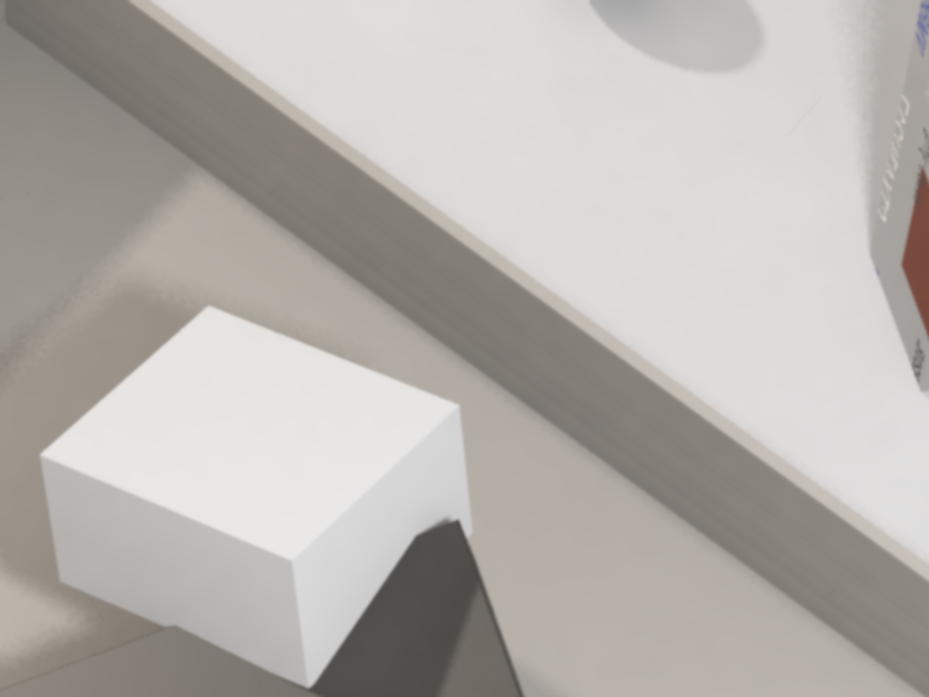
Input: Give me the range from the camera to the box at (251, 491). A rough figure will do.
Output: 201 cm
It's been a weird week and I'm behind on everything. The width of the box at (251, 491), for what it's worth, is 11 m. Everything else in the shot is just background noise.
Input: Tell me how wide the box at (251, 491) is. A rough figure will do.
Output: It looks closer to 11 cm, so I'd double-check that 11 m.
